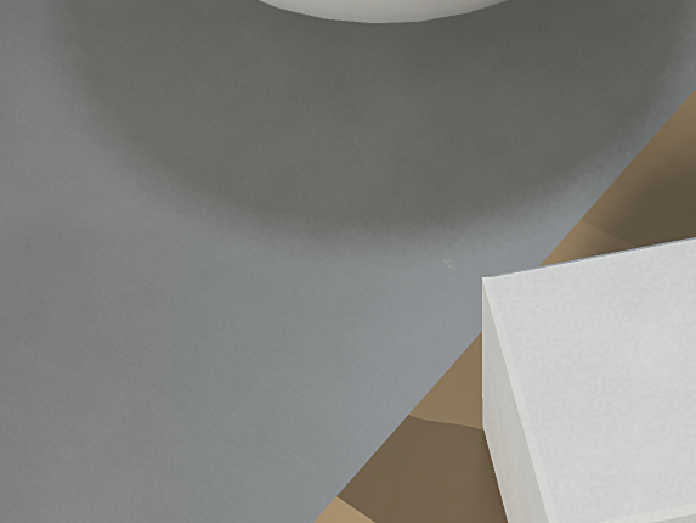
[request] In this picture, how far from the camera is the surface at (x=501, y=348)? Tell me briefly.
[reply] 34 centimeters, roughly.
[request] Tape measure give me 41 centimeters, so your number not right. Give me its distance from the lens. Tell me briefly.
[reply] The stated value is 41 centimeters.
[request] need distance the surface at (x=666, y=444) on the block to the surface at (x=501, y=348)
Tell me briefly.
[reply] I get 4 centimeters.
